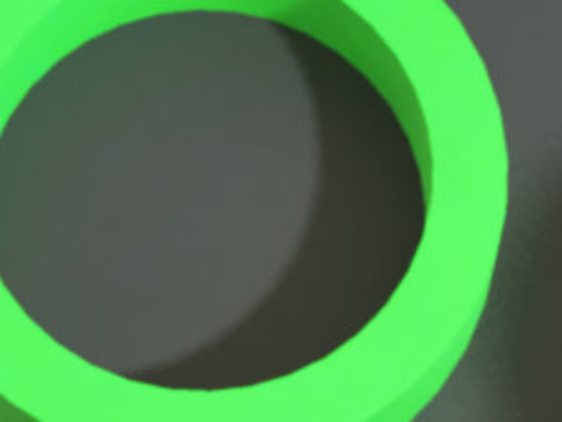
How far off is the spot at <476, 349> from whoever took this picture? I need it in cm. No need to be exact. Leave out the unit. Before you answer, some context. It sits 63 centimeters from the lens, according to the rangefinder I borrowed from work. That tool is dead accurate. 63
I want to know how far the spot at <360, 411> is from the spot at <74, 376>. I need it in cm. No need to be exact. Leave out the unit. 5
